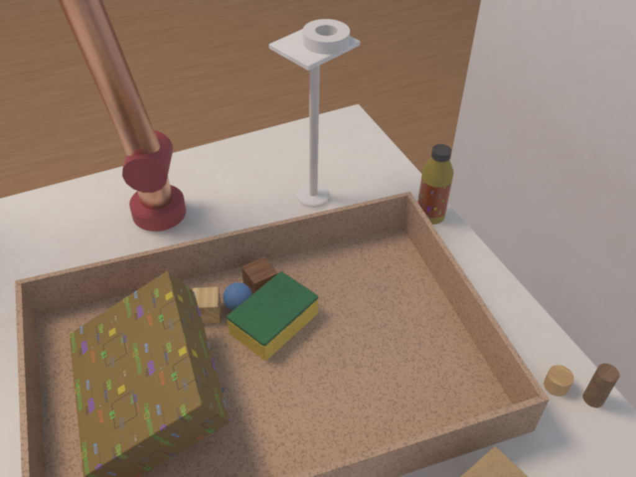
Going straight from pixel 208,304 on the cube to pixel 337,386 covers 0.21 metres.
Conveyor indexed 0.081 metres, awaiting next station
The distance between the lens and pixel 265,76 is 3.17 metres.
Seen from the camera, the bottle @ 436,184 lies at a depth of 1.06 metres.
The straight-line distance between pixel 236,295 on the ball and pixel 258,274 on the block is 0.05 metres.
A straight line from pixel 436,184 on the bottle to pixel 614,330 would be 0.51 metres long.
